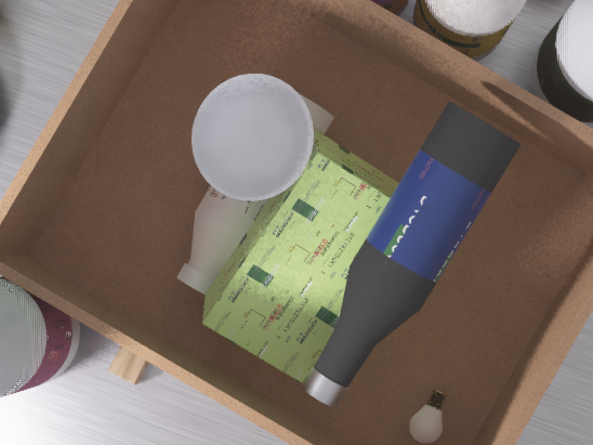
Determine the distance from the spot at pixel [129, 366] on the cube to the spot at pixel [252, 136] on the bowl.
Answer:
21.6 centimeters.
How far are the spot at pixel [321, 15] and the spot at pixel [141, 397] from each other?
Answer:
33.8 centimeters.
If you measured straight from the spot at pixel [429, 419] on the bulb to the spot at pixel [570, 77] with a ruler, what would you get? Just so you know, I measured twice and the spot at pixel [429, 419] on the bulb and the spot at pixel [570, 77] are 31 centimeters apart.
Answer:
31 centimeters.
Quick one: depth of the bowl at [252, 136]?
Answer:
127.5 centimeters.
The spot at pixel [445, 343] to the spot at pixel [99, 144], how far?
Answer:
32.7 centimeters.
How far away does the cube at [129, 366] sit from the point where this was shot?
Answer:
134.9 centimeters.
